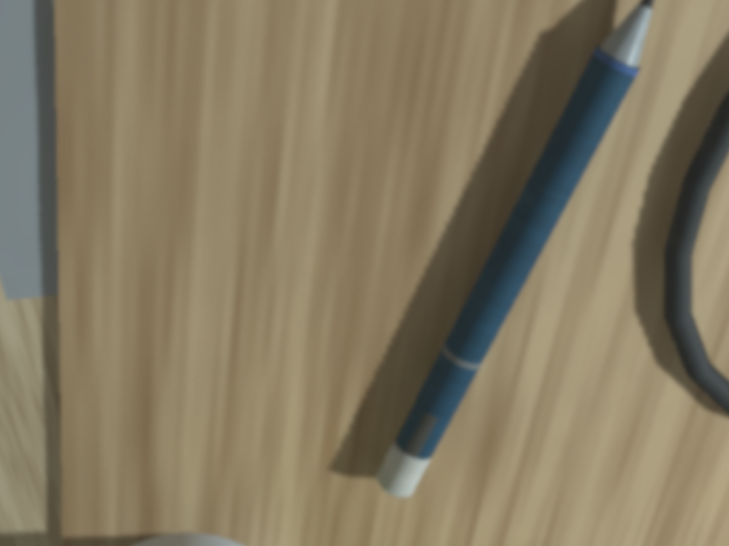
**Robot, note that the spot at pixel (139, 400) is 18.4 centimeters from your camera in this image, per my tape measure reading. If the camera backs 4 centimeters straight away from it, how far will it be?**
Going by the figure you gave, it's 22.4 centimeters.

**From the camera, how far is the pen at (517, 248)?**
Depth: 16.8 centimeters.

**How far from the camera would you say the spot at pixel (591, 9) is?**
The depth is 15.9 centimeters.

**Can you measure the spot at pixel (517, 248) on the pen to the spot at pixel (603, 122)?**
2.4 centimeters

